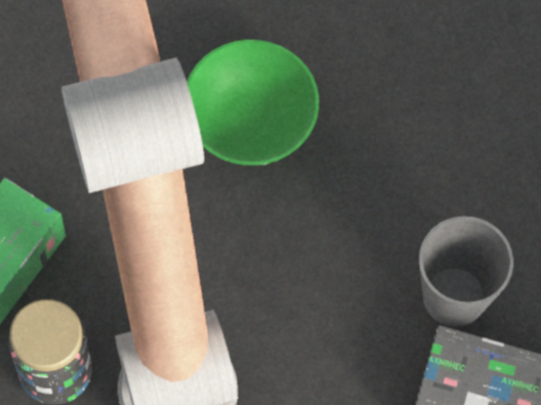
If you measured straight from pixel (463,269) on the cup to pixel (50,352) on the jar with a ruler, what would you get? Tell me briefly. 0.44m or so.
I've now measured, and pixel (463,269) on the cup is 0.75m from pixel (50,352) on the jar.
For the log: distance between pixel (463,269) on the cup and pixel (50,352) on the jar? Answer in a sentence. You said it's 0.75m.
